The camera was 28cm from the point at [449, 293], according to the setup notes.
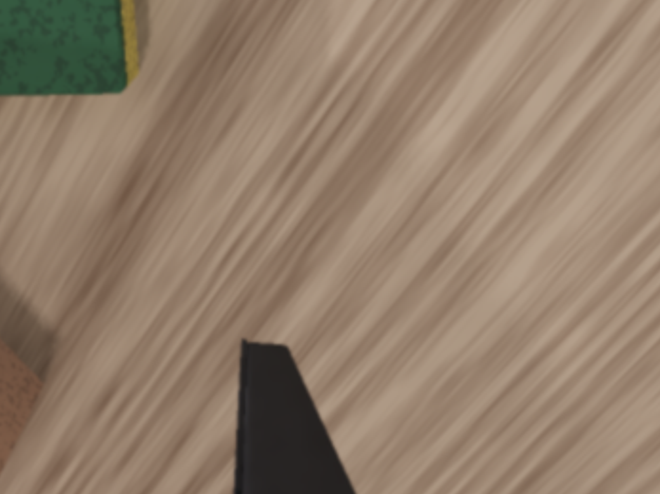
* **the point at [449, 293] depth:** 28cm
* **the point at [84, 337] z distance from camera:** 27.6cm
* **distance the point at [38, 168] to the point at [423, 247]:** 14.3cm
